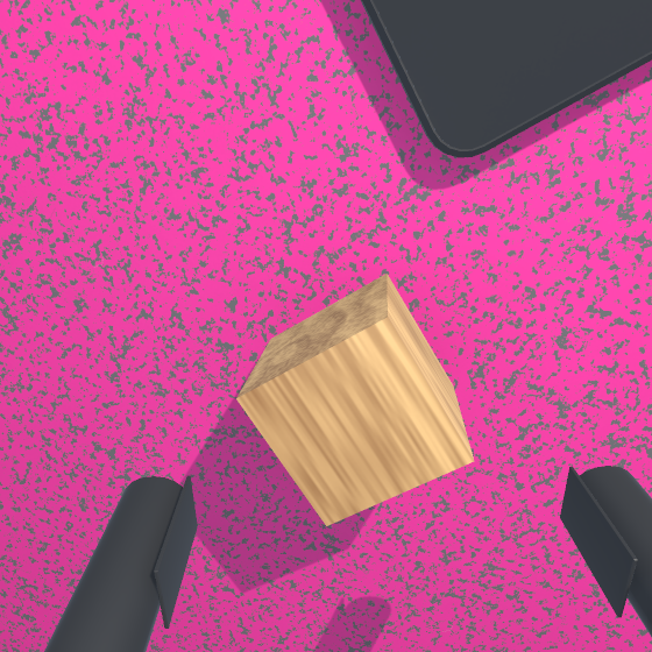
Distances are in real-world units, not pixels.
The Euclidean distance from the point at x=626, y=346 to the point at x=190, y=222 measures 12.8 cm.
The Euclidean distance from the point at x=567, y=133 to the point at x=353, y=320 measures 7.2 cm.
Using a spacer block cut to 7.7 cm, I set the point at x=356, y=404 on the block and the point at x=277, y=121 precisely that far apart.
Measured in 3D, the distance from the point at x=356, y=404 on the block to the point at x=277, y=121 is 7.7 cm.
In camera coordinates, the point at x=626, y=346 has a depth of 15.1 cm.
